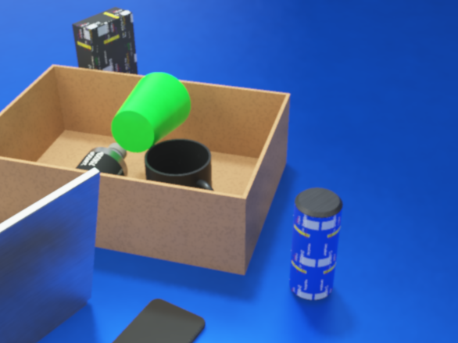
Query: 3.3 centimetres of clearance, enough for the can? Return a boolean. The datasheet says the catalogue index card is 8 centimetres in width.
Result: false
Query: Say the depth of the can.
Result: 74.3 centimetres
